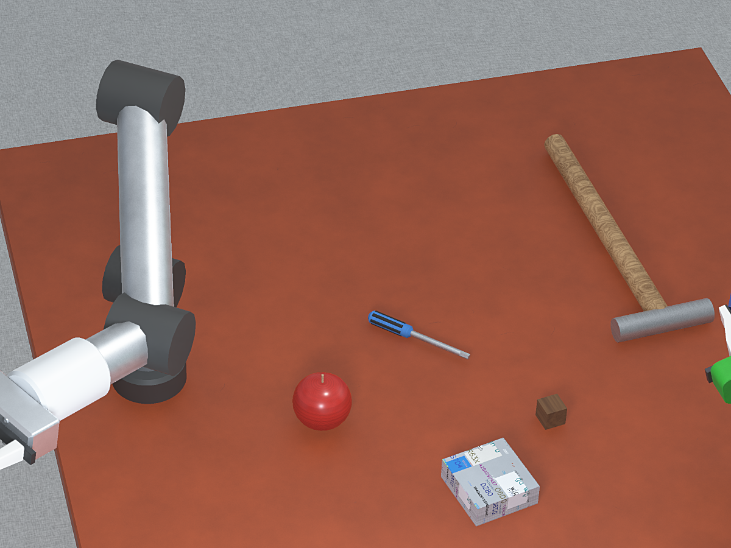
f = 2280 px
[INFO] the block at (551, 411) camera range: 2.34m
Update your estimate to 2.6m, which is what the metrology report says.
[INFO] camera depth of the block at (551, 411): 2.6m
